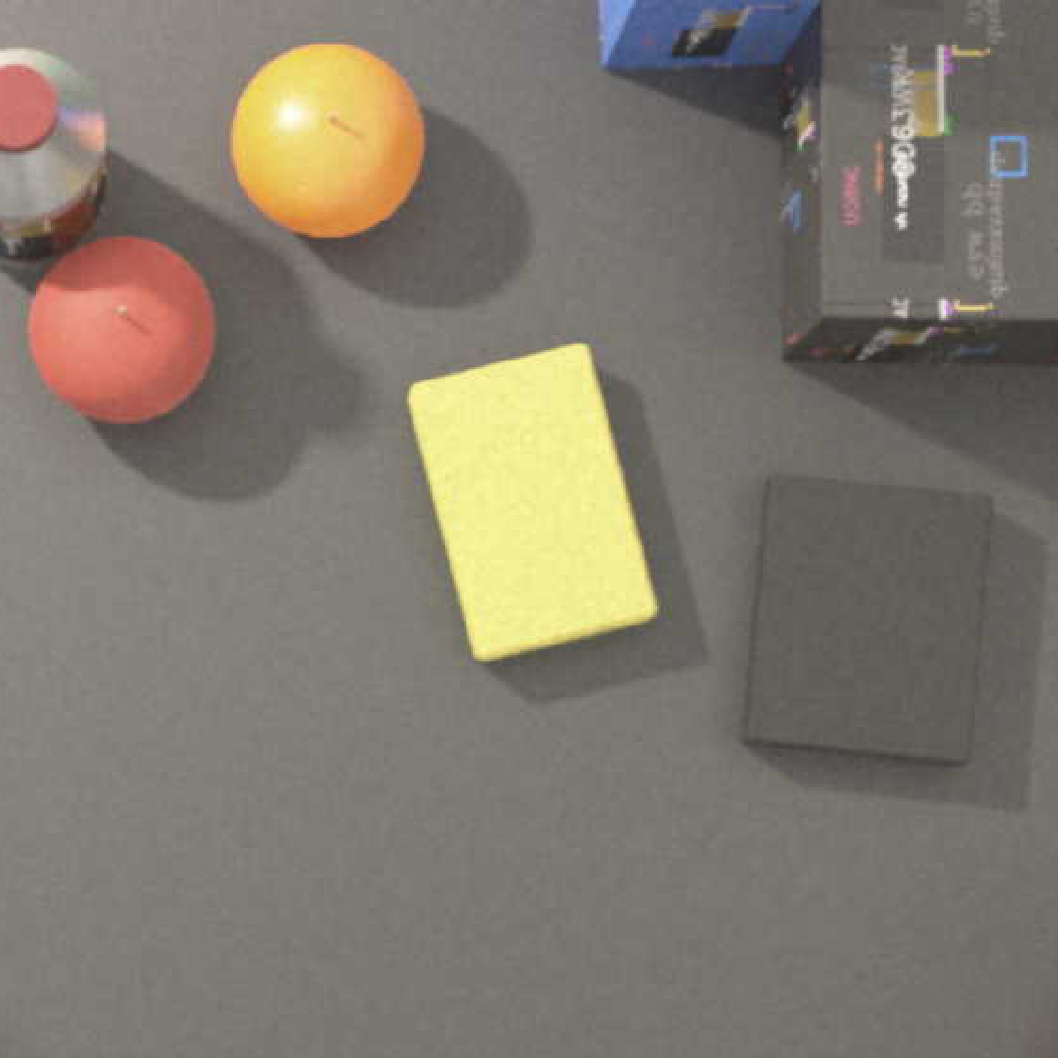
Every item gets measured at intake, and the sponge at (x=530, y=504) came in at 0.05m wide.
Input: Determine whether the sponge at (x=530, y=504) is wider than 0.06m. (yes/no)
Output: no
